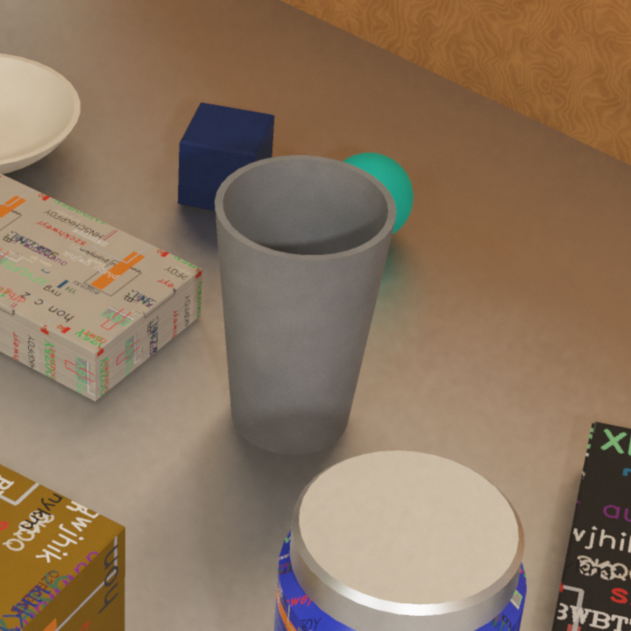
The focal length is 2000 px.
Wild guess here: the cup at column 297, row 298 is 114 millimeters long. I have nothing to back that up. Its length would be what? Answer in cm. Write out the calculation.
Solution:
Depth ~ 77.8 cm
Opposite edges: (301, 155), (324, 448)
Size in the image = sqrt((324 - 301)**2 + (448 - 155)**2) = 294 px
True size = depth * size in the image / focal length = 77.8 * 294 / 2000 = 11.4 cm
